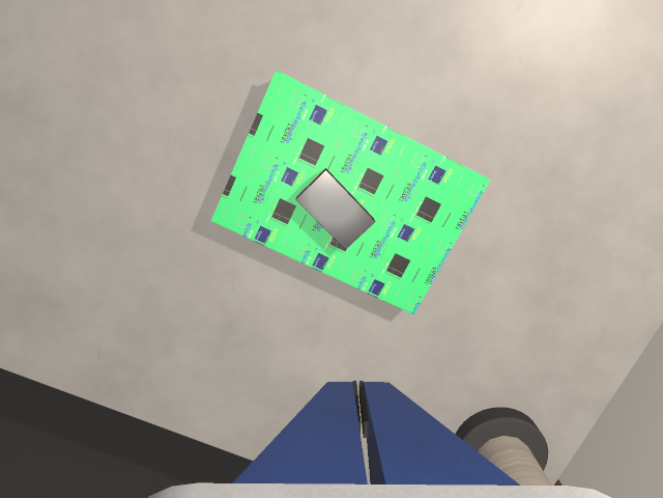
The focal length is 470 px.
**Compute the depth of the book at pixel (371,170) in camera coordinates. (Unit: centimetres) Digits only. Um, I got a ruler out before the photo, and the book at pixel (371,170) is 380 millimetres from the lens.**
38

